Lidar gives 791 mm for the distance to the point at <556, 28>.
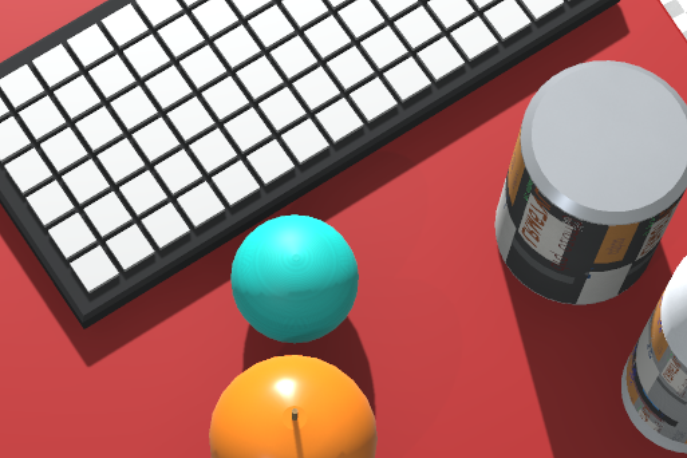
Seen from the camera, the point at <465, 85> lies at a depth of 782 mm.
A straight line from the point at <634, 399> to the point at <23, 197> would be 218 mm long.
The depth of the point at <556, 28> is 791 mm.
